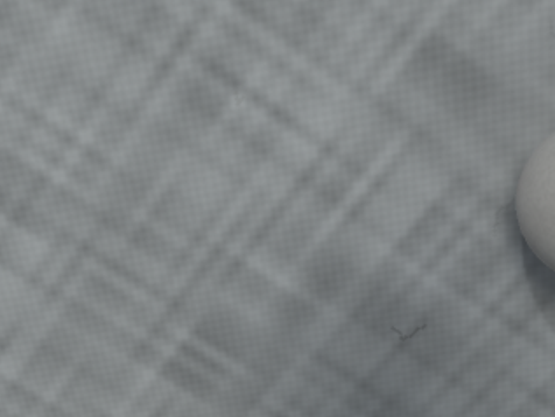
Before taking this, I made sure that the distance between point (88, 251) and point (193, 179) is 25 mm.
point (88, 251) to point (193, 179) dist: 25 mm
